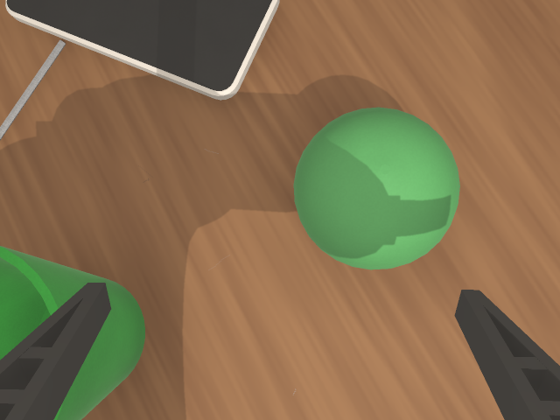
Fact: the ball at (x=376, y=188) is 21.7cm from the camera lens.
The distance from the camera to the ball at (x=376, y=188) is 21.7cm.
